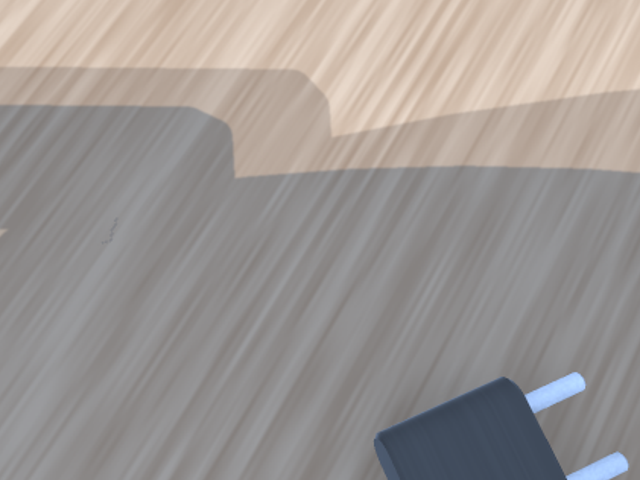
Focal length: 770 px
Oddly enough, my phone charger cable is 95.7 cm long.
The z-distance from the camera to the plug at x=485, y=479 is 15.4 cm.
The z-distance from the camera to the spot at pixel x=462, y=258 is 18.6 cm.
